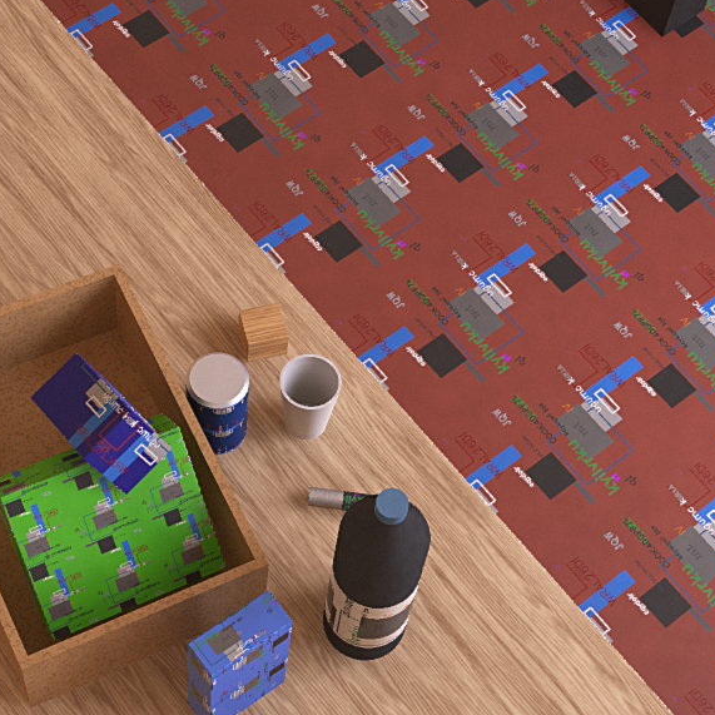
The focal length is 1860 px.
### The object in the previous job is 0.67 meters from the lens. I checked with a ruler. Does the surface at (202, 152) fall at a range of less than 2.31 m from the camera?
nope

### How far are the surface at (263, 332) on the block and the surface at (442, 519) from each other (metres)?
0.29 m

